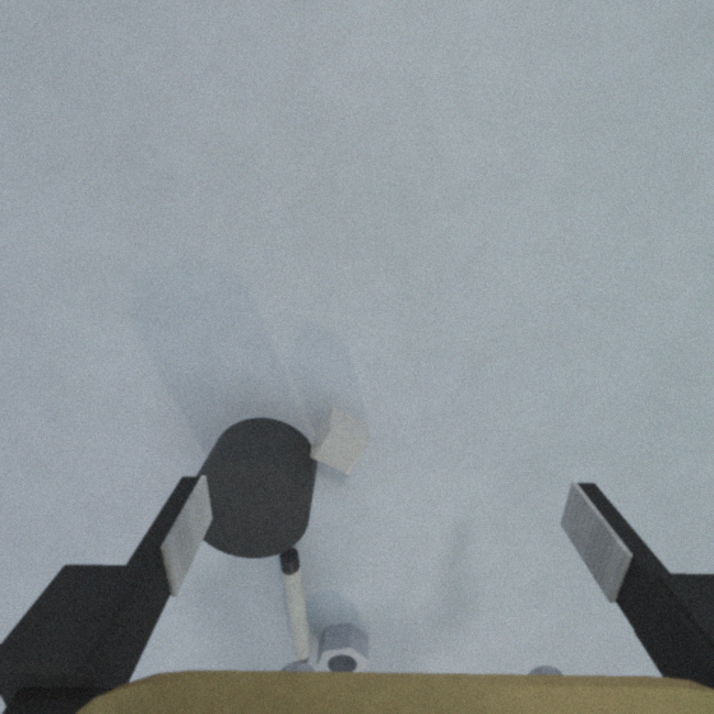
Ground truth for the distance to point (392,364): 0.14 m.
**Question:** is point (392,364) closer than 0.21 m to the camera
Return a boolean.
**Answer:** True

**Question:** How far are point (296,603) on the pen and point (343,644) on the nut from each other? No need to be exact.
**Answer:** It comes to 0.03 m.

